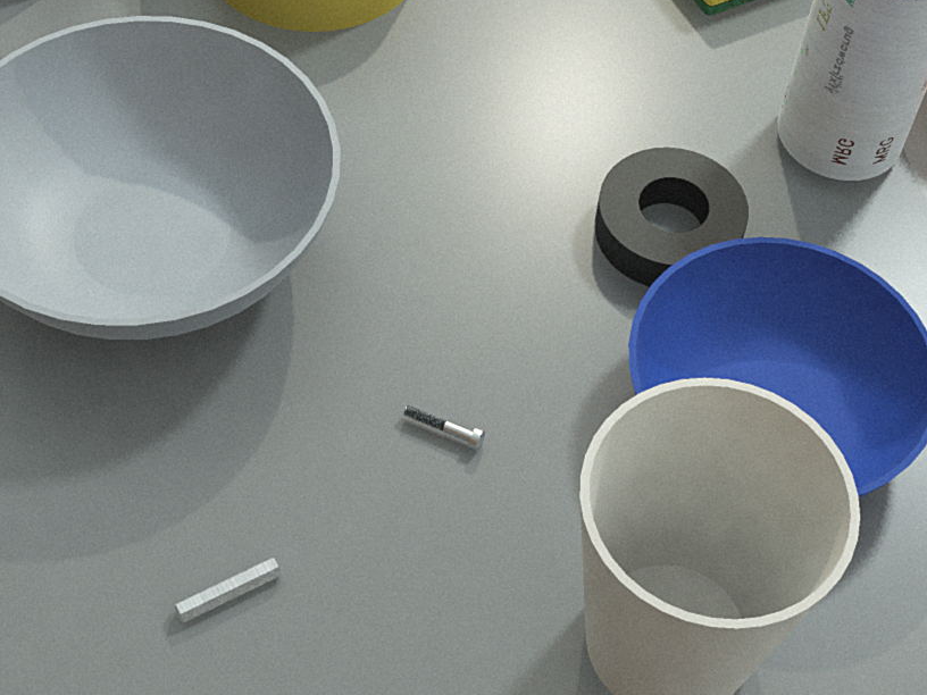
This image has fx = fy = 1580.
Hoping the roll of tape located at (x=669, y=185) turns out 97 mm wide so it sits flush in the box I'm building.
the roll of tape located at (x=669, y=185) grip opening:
70 mm
